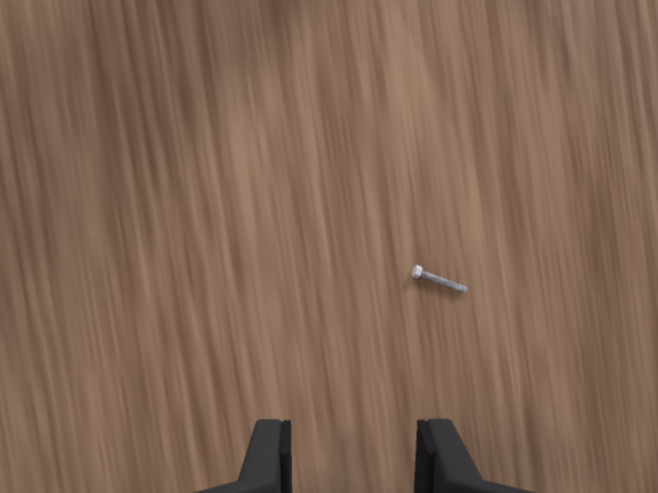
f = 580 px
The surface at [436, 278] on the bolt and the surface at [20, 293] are 6.8 in apart.
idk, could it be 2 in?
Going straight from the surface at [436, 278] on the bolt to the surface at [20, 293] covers 6.8 in.
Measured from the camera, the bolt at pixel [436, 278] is 10.1 in away.
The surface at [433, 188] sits 10.2 in from the camera.
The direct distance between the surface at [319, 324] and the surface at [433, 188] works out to 3.1 in.
